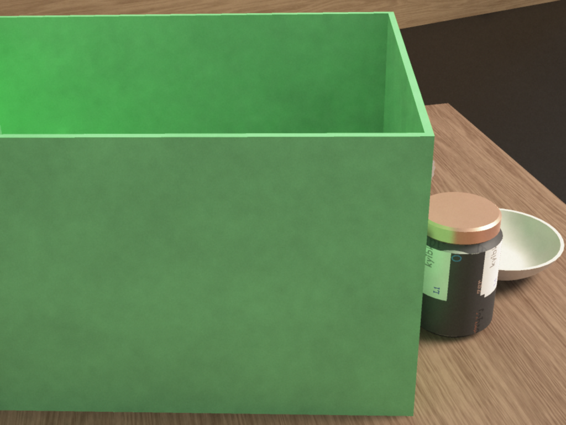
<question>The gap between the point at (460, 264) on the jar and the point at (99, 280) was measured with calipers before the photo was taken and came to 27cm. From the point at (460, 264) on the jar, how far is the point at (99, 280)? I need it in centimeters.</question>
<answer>27cm</answer>
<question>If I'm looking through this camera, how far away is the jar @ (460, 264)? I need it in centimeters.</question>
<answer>approximately 59cm</answer>
